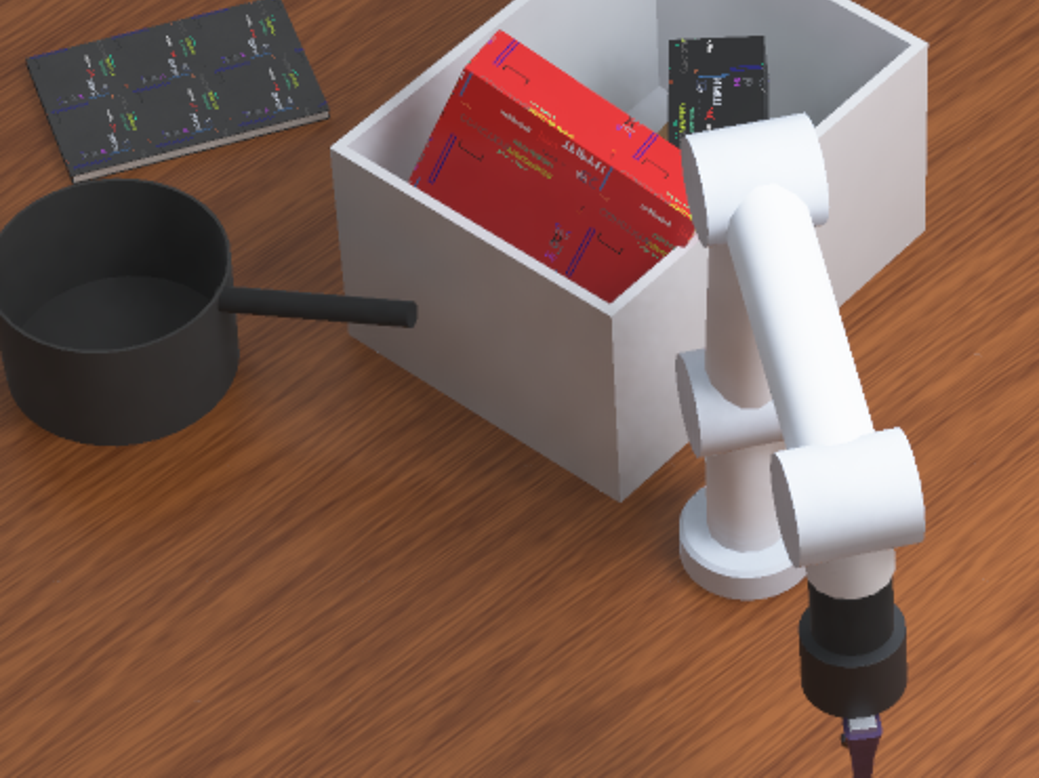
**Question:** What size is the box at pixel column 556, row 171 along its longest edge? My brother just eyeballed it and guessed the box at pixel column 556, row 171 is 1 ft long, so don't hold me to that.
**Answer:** Roughly 0.7 ft.

